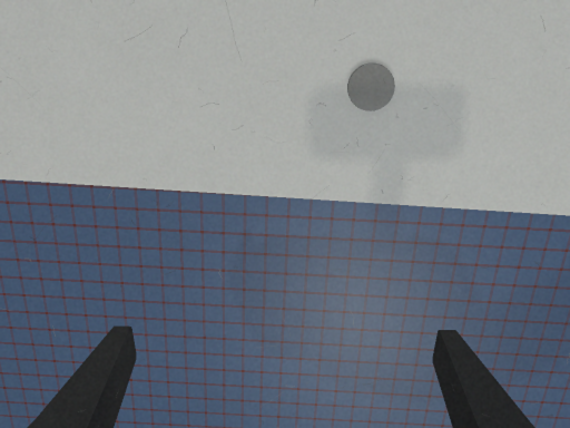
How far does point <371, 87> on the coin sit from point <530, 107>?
7.4 centimeters

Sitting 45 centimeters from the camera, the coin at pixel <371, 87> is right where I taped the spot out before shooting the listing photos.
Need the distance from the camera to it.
45 centimeters

